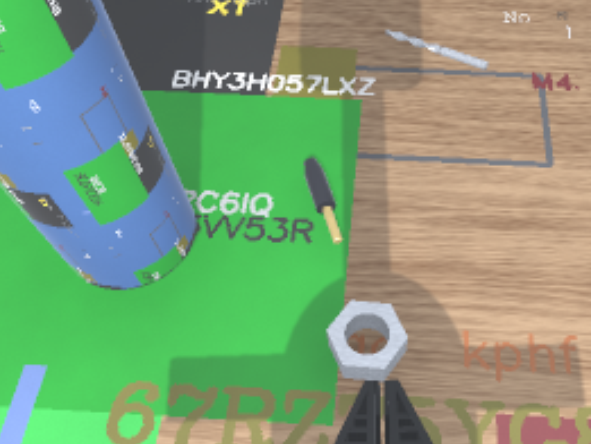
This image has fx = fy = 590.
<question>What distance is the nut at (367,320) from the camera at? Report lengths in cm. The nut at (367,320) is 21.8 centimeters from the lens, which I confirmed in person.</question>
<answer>21.8 centimeters.</answer>
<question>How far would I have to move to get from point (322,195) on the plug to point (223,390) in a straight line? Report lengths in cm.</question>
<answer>8.9 centimeters.</answer>
